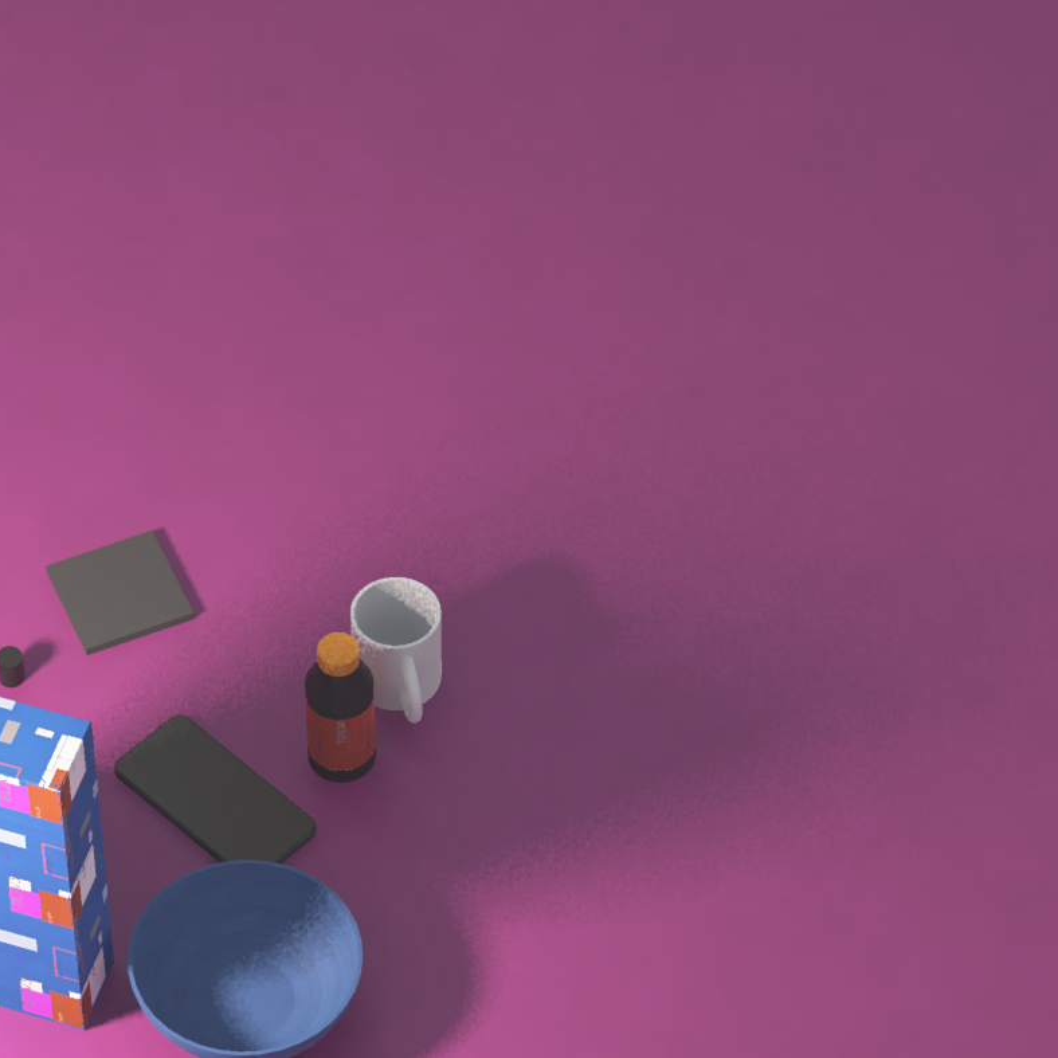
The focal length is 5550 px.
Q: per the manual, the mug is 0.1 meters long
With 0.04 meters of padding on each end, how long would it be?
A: That comes to 0.18 meters.
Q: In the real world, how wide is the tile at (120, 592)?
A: 0.09 meters wide.
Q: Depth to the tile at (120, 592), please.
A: 4.3 meters.
